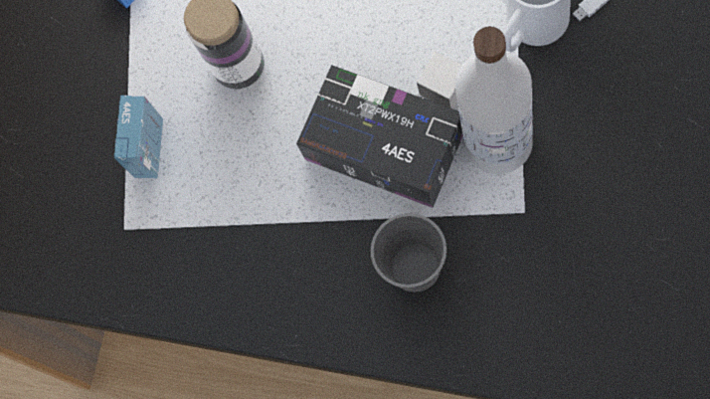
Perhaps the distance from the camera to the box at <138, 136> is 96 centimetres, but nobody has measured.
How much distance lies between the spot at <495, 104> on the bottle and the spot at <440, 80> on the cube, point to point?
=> approx 20 centimetres
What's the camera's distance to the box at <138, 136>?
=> Estimated at 153 centimetres.
